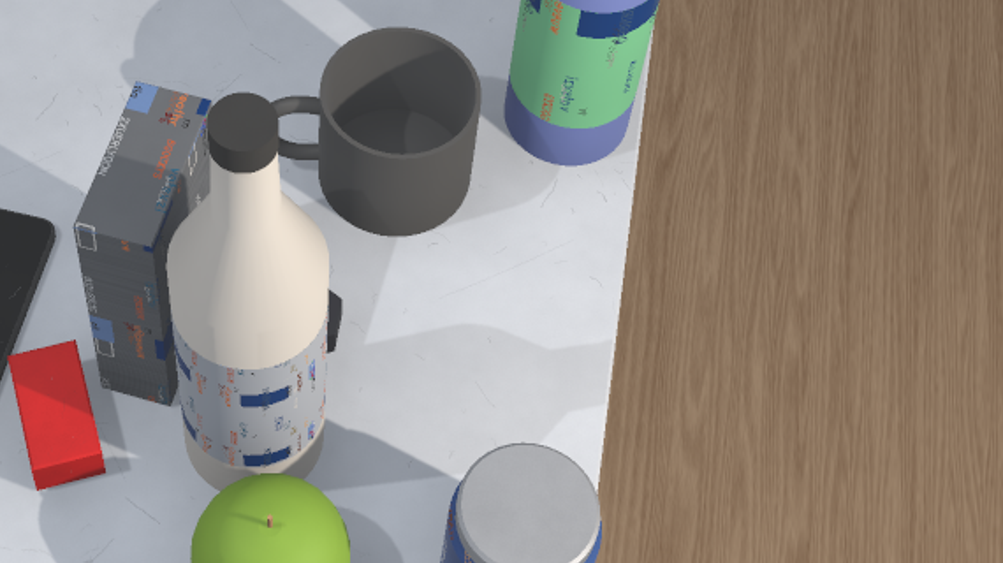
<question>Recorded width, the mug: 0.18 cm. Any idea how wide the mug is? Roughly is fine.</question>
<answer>That 0.18 cm doesn't fit this picture. I'd estimate 11 cm.</answer>
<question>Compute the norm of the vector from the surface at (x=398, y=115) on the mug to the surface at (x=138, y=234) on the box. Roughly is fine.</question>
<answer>29 cm</answer>
